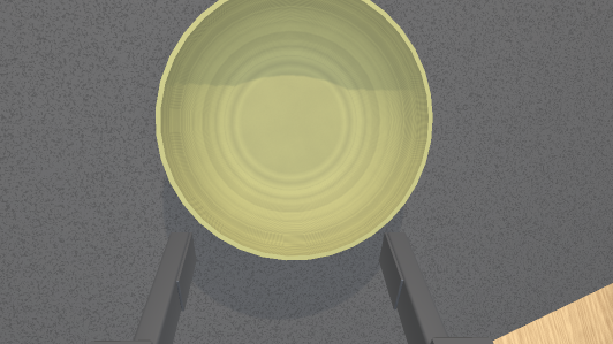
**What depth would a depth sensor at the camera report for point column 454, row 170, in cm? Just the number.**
32.5

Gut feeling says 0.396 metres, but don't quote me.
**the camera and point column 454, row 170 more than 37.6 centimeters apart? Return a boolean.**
False

